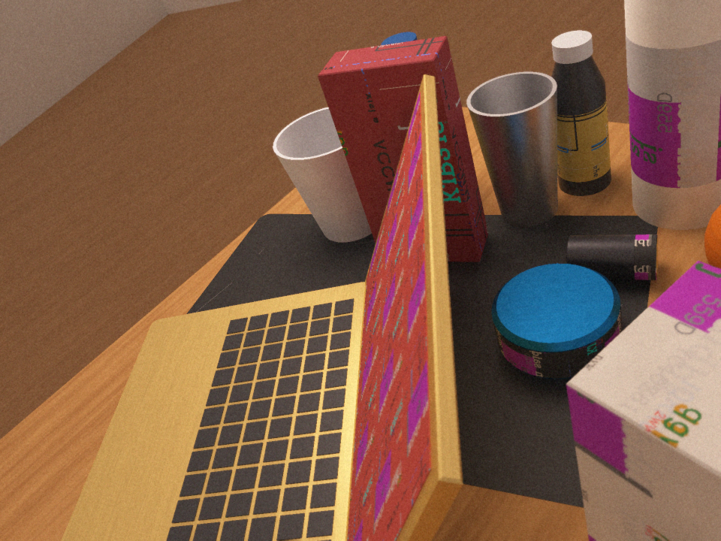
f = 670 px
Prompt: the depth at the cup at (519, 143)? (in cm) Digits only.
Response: 51.8

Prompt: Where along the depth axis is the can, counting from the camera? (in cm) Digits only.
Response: 44.3

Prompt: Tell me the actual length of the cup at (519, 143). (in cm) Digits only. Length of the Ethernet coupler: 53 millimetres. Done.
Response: 12.6

